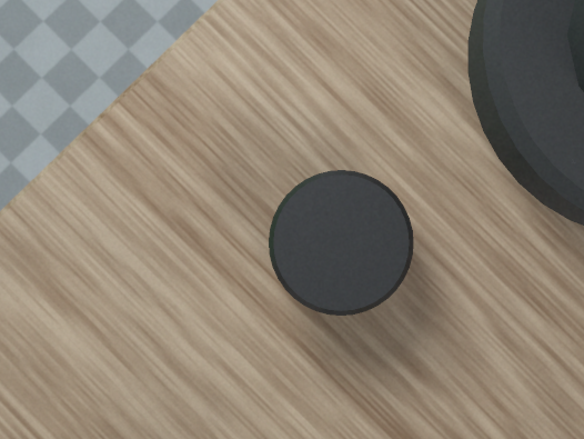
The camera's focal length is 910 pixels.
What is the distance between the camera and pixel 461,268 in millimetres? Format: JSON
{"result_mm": 276}
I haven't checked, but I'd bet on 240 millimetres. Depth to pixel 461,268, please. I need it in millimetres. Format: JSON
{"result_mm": 276}
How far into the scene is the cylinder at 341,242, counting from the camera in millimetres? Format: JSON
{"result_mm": 253}
